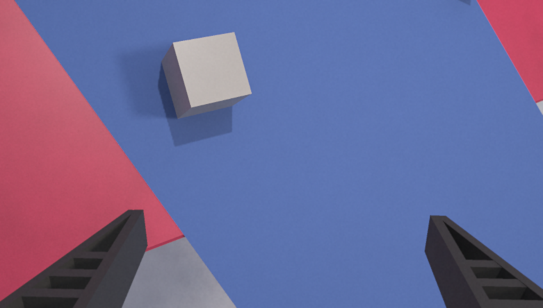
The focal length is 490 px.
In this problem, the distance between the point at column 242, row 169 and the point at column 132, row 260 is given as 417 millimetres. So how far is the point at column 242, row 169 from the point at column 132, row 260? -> 417 millimetres
